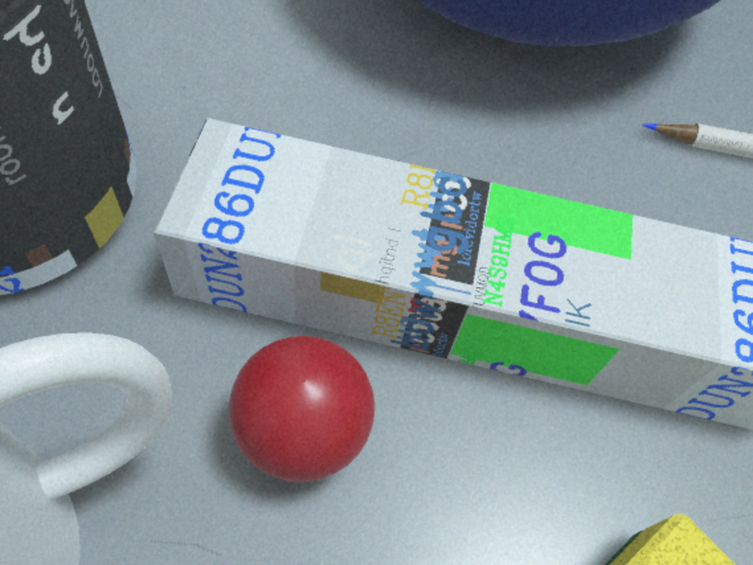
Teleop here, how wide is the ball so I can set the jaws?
3.8 cm.

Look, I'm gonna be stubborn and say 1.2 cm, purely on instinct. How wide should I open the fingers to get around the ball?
3.8 cm.

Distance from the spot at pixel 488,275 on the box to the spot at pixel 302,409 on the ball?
6.6 cm.

